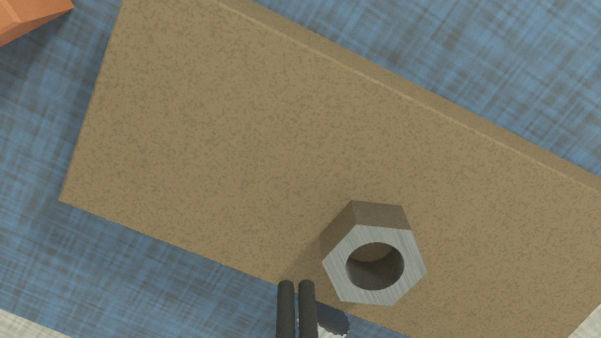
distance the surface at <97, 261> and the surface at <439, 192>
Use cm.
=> 16.1 centimetres
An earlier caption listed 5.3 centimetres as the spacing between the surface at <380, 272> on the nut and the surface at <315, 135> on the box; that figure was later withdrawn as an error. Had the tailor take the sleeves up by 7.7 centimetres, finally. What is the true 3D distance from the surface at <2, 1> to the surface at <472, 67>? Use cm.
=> 16.3 centimetres
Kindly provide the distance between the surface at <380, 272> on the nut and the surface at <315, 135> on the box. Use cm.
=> 5.7 centimetres
